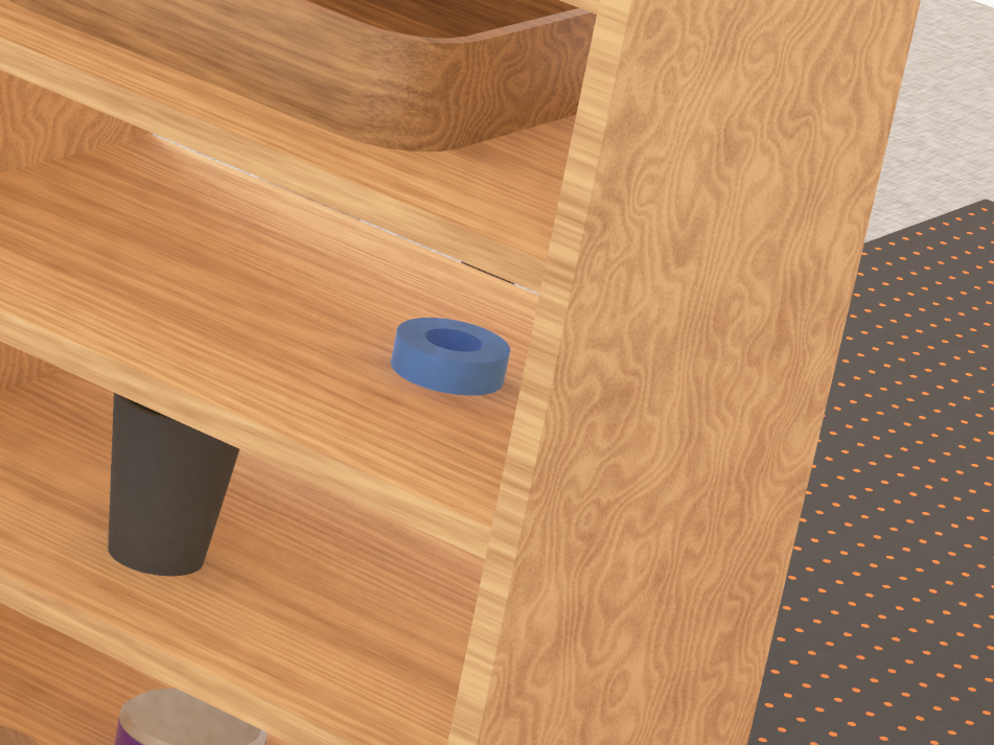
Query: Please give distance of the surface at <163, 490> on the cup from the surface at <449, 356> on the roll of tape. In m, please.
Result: 0.18 meters
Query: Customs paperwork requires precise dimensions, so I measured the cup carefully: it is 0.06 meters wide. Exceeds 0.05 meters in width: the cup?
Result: yes
